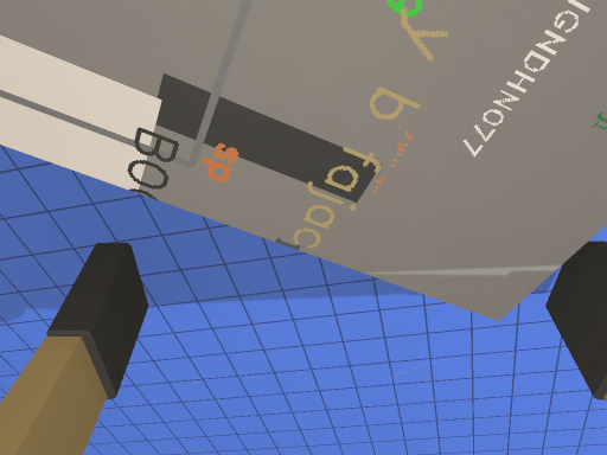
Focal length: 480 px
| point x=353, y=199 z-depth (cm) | 10 |
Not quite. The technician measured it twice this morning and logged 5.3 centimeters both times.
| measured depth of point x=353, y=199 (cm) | 5.3 |
